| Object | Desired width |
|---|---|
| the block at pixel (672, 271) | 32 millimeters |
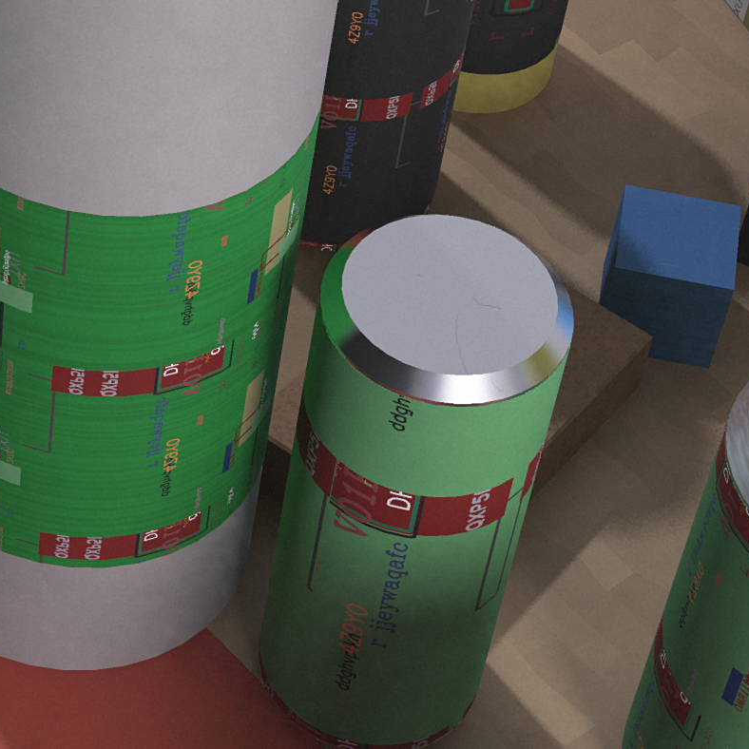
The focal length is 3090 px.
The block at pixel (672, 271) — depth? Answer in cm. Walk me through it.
Actual size ~ 3.5 cm
Edge pixels: (603, 264), (733, 289)
Size in pixels = sqrt((733 - 603)**2 + (289 - 264)**2) = 132 px
Distance = focal length * actual size / size in pixels = 3090 * 3.5 / 132 = 81.9 cm
